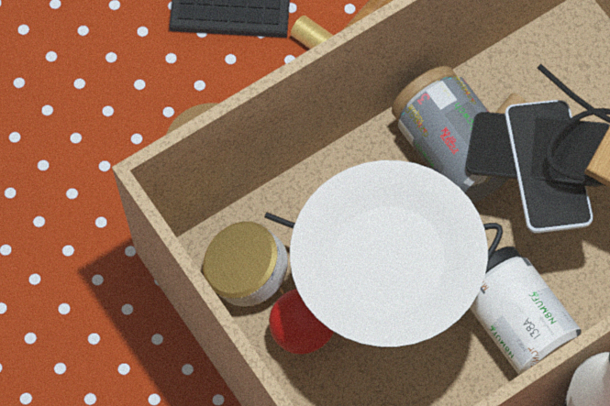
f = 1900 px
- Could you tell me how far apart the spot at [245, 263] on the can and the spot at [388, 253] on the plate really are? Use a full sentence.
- From the spot at [245, 263] on the can to the spot at [388, 253] on the plate it is 0.6 ft.
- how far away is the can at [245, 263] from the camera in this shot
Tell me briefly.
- The depth of the can at [245, 263] is 6.4 ft.
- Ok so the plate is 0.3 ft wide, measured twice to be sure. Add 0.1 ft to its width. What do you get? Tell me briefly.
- Going by the figure you gave, it's 0.4 ft.
